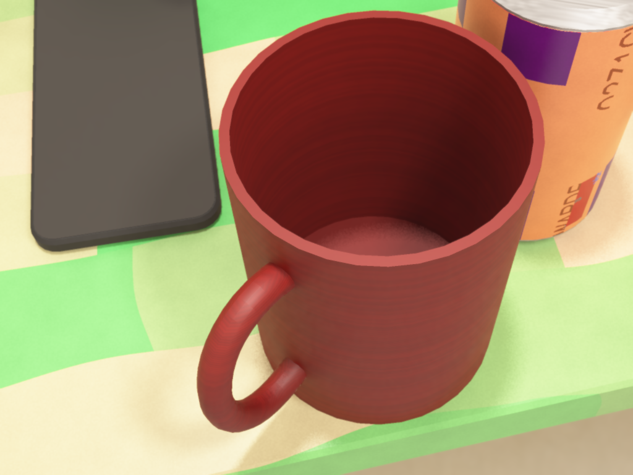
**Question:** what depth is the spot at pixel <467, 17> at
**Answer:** about 10.9 in

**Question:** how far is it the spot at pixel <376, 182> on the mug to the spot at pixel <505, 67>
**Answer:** about 3.7 in

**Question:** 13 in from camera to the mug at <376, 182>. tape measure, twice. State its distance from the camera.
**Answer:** 13 in

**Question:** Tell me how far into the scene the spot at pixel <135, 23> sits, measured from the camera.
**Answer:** about 16 in

